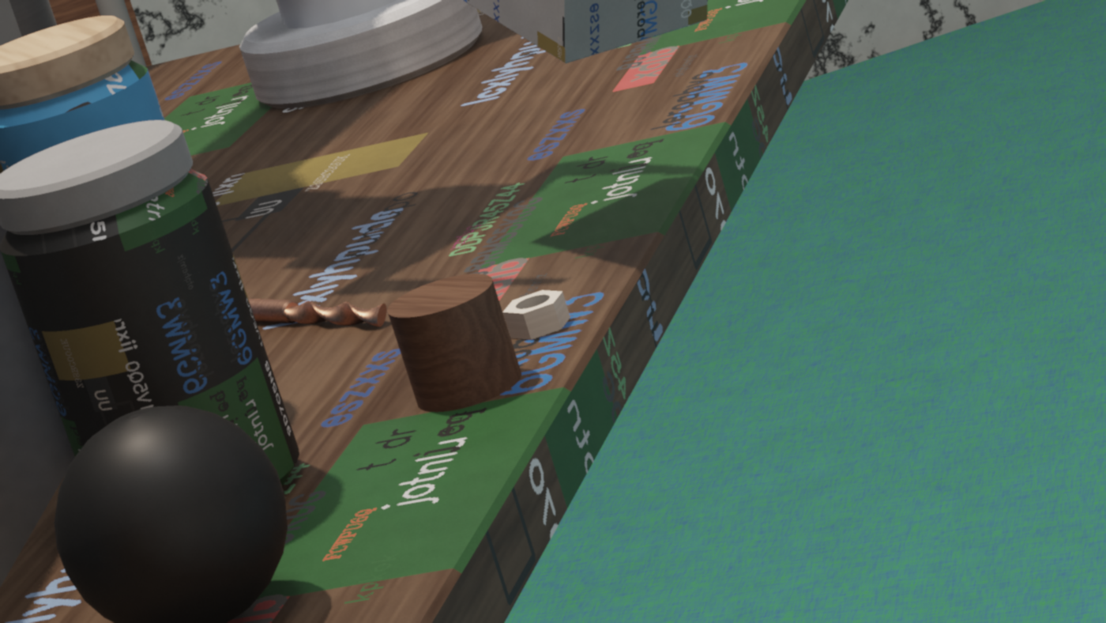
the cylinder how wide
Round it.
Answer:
4 cm
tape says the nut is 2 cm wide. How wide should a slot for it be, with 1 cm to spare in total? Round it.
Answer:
3 cm
